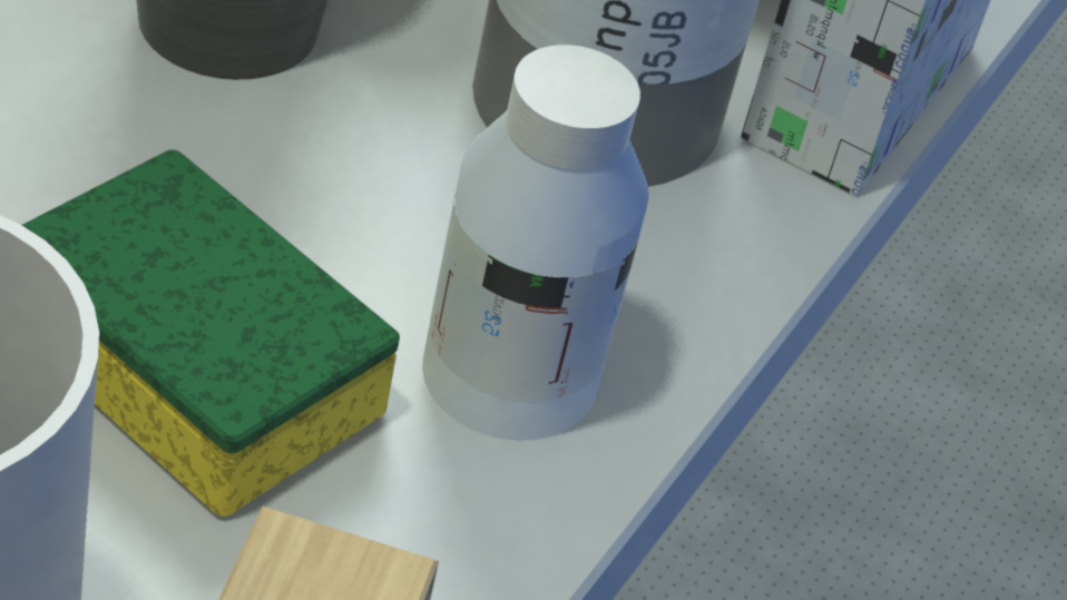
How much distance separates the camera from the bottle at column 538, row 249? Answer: It's roughly 22.1 inches from the lens.
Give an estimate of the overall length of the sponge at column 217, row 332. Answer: It measures roughly 3.6 inches.
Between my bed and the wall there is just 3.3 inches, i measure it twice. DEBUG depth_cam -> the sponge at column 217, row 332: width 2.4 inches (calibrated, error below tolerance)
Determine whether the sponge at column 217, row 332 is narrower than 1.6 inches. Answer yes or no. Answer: no
